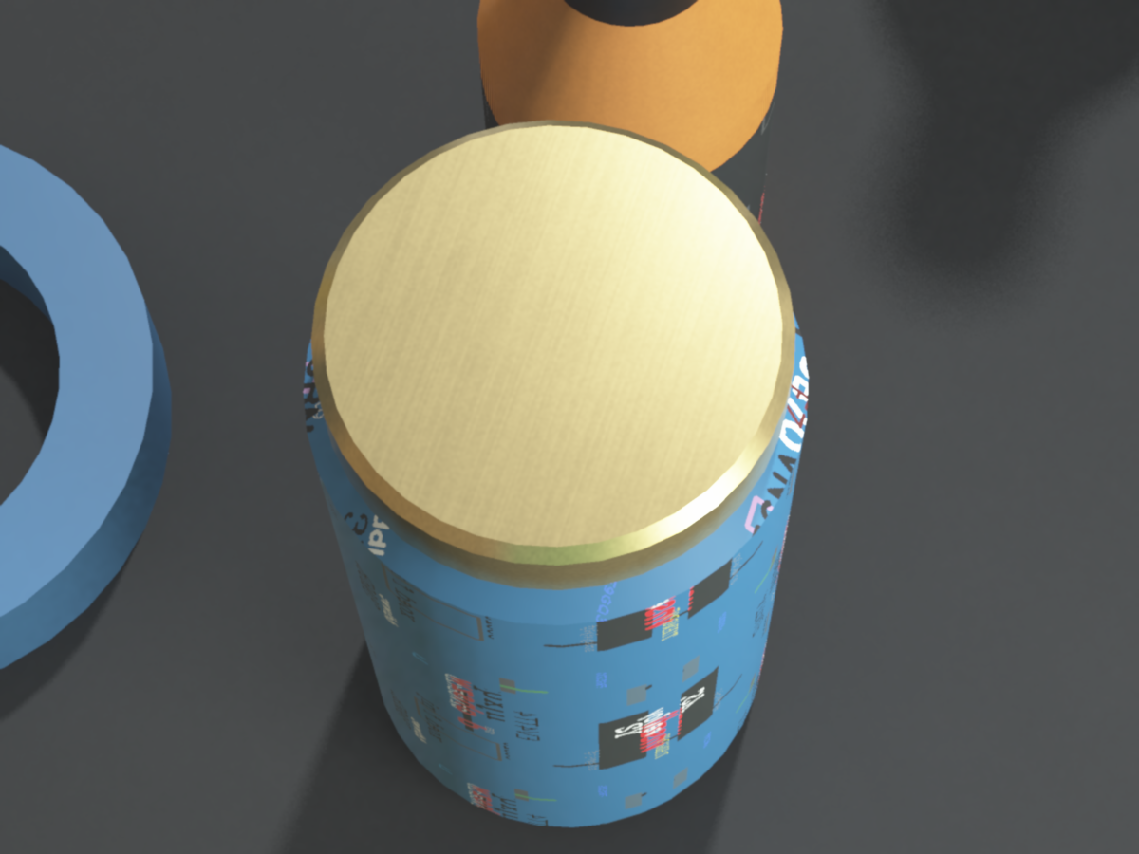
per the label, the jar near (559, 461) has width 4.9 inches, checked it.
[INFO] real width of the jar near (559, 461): 4.9 inches
